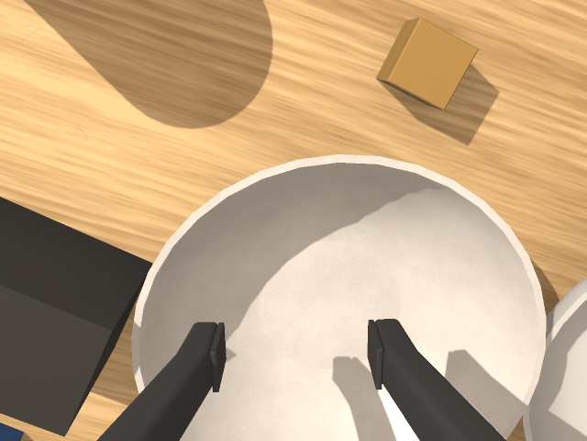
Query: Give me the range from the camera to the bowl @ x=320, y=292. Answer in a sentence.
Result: The distance from the camera to the bowl @ x=320, y=292 is 25.5 cm.
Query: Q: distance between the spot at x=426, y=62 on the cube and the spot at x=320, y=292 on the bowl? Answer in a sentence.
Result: Going straight from the spot at x=426, y=62 on the cube to the spot at x=320, y=292 on the bowl covers 11.7 cm.
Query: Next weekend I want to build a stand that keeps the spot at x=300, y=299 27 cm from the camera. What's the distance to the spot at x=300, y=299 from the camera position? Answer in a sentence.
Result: The spot at x=300, y=299 sits 25.6 cm from the camera.
